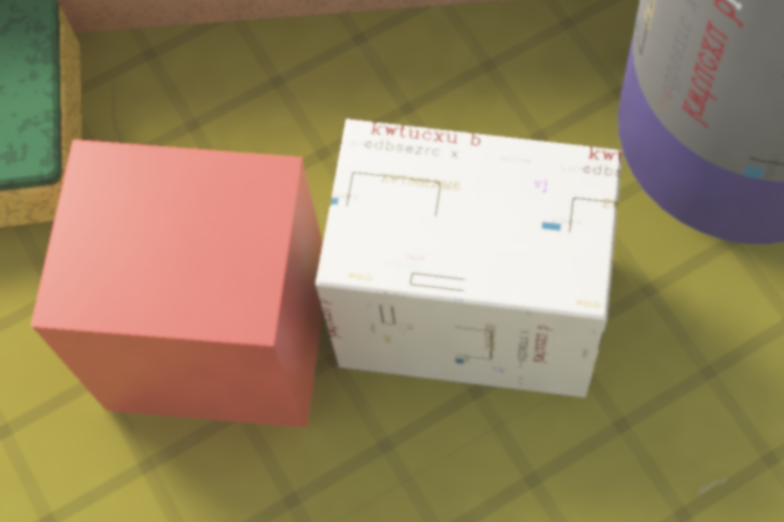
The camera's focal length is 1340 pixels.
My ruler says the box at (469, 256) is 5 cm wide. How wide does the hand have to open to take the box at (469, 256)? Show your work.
True size: about 5.0 cm (as stated)
So the width is 5.0 cm.
